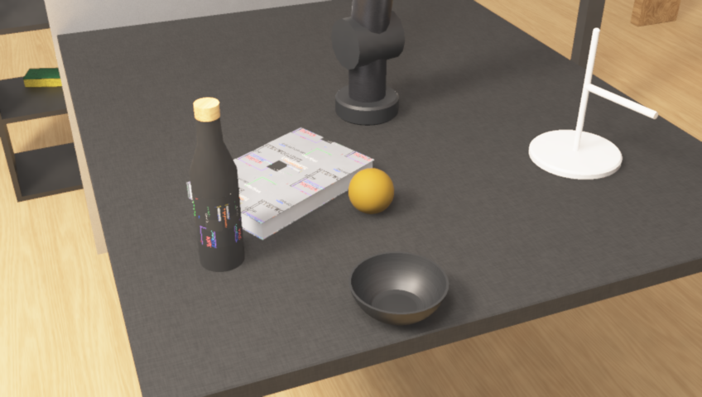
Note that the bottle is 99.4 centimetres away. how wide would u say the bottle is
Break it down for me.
Distance from the camera = 99.4 cm, as given
Endpoints: (191, 187), (238, 182)
Size in pixels = √((238 − 191)² + (187 − 182)²) = 47 px
Focal length ≈ 800 px
Physical size = distance from the camera × size in pixels ÷ focal length = 99.4 × 47 ÷ 800 = 5.8 cm
